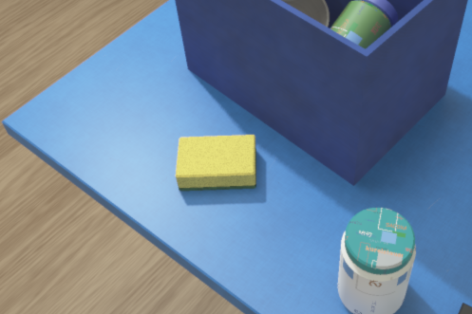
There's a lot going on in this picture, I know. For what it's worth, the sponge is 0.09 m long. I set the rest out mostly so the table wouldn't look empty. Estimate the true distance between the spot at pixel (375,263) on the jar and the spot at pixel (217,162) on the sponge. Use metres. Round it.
I get 0.25 m.
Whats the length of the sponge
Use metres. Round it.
I'll go with the given 0.09 m.
